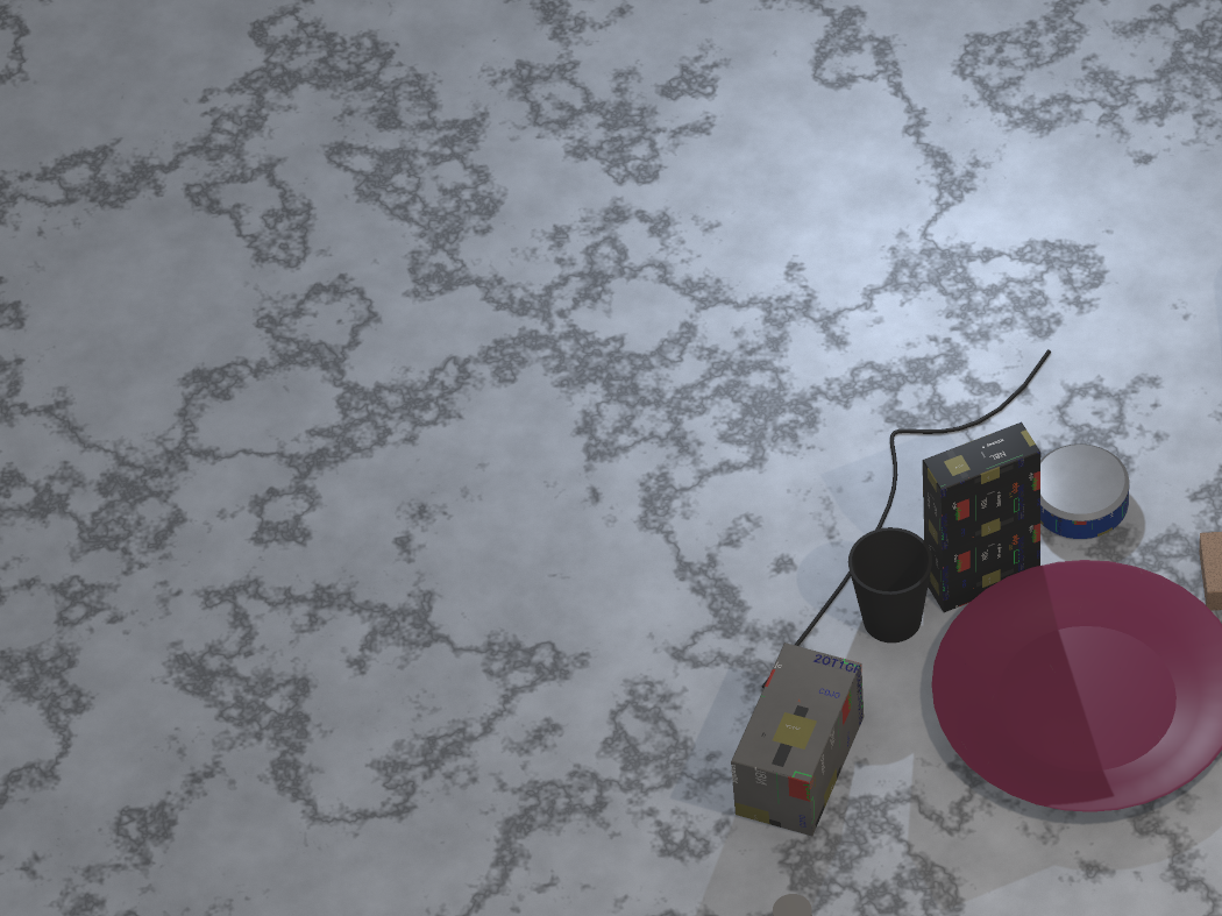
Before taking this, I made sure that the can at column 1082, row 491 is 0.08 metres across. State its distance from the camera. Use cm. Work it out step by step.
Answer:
Actual size ~ 8.0 cm, as given
Opposite edges: (1041, 491), (1128, 491)
Size in the image = 1128 - 1041 = 87 px
Focal length ~ 4770 px
Depth = focal length * actual size / size in the image = 4770 * 8.0 / 87 = 438.6 cm
